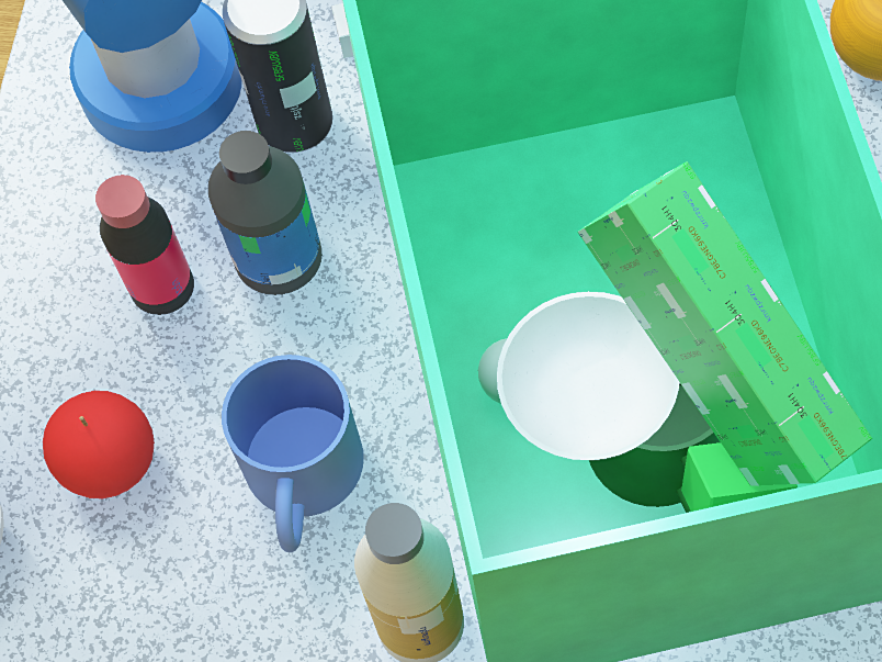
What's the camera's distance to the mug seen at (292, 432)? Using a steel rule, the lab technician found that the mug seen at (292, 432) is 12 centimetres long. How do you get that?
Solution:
Actual size = 12.0 cm (as stated)
Edge pixels: (260, 361), (330, 508)
Size in pixels = √((330 − 260)² + (508 − 361)²) = 163 px
Focal length ≈ 1770 px
Depth = focal length × actual size ÷ size in pixels = 1770 × 12.0 ÷ 163 = 130.3 cm
